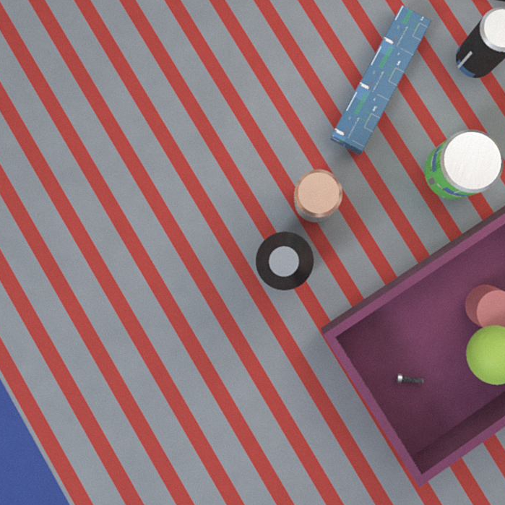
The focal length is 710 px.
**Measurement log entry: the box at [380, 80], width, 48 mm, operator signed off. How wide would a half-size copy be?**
24 mm.

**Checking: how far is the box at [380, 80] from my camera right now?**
1031 mm.

